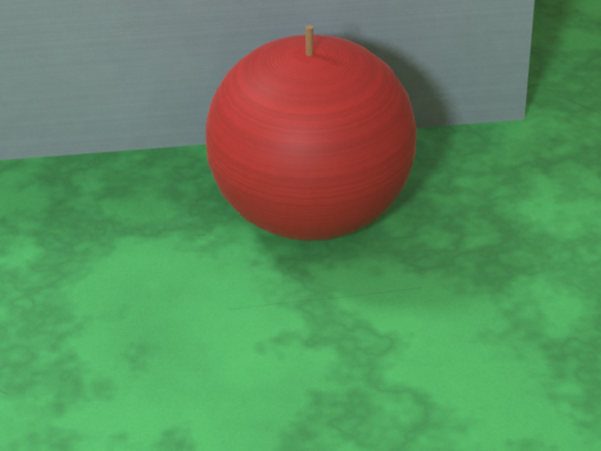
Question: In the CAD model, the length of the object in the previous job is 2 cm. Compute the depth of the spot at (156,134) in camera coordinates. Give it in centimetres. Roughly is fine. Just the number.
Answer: 58

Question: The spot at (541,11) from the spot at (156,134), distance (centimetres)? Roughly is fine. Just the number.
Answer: 18

